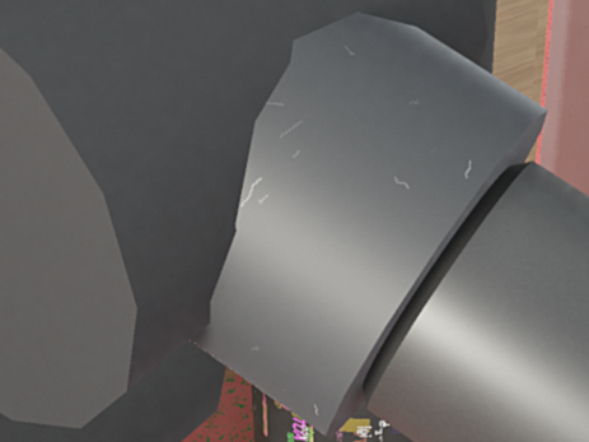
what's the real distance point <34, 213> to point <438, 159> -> 6.7 cm
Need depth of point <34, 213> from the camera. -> 26.8 cm
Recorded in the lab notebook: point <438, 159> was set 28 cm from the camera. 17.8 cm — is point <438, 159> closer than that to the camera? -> no
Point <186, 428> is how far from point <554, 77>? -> 96.4 cm
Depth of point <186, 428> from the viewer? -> 51 cm
